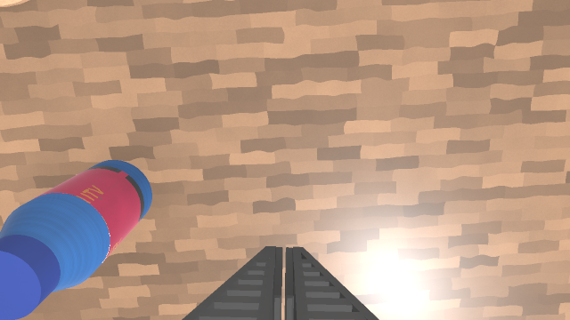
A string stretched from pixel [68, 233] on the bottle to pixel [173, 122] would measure 93 millimetres.
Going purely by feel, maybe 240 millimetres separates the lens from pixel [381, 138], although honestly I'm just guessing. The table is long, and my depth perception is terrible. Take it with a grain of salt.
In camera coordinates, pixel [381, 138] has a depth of 236 millimetres.
